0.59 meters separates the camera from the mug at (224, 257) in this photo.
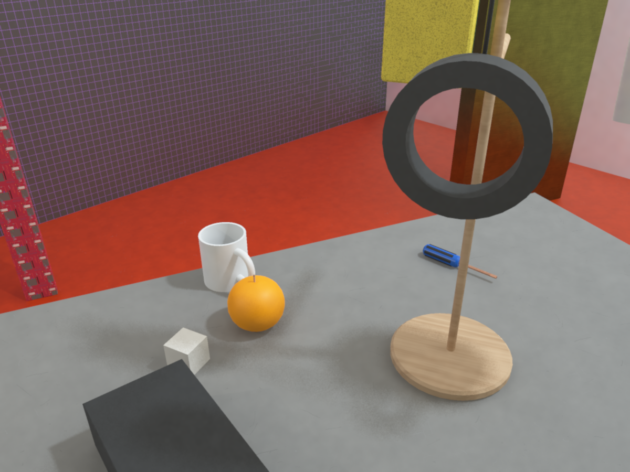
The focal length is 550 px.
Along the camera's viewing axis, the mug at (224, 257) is 0.59 meters out.
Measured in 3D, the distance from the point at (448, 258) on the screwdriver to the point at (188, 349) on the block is 0.323 meters.
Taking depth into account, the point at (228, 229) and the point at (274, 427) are 0.252 meters apart.
